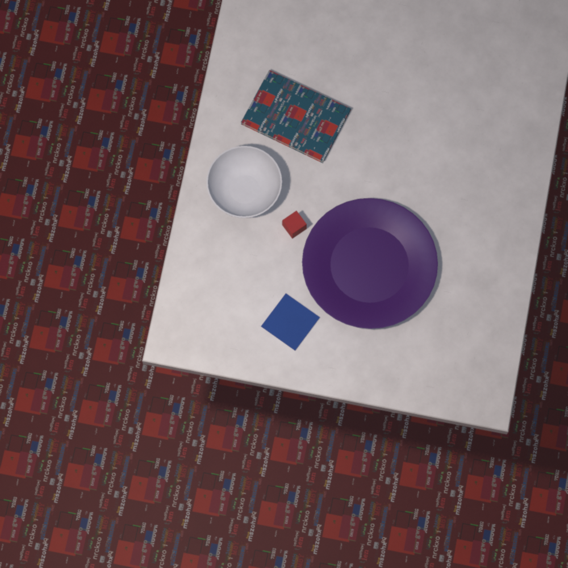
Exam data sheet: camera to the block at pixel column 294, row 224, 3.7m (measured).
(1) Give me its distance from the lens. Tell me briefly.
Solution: It's 3.7m away.
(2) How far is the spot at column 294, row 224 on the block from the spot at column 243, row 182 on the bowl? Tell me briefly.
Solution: 0.14m
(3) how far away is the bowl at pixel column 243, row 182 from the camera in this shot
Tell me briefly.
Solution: Depth: 3.76m.
